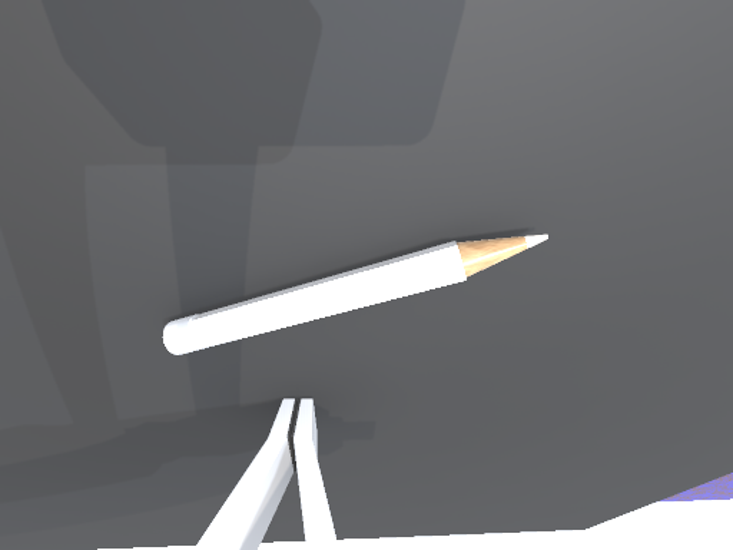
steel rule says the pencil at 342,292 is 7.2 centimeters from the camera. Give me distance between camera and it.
7.2 centimeters
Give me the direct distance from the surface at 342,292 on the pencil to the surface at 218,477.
~17 centimeters
